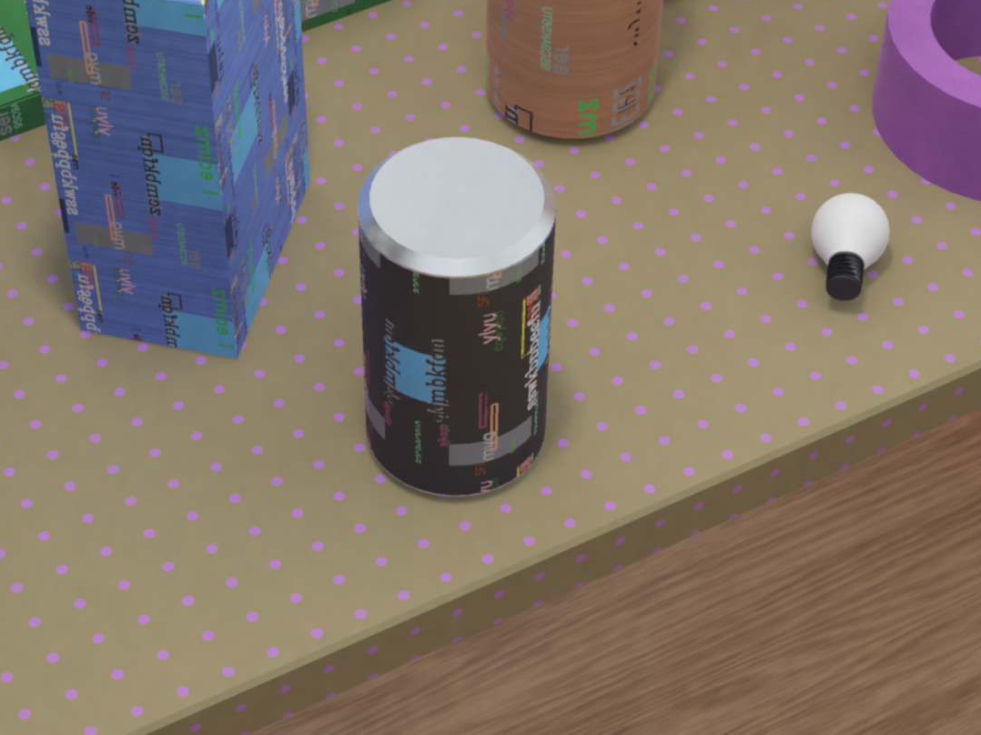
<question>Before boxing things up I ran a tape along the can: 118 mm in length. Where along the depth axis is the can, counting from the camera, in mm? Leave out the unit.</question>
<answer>686</answer>
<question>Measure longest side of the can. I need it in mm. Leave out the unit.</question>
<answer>118</answer>
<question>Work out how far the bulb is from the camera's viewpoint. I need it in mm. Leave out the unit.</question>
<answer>802</answer>
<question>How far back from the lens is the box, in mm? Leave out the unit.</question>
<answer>717</answer>
